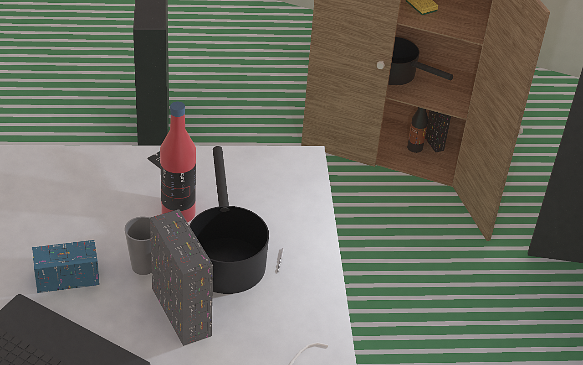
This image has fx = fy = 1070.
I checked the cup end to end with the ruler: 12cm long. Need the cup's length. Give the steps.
True span = 12.0 cm, as given
No estimate is needed, so the answer is 12.0 cm.
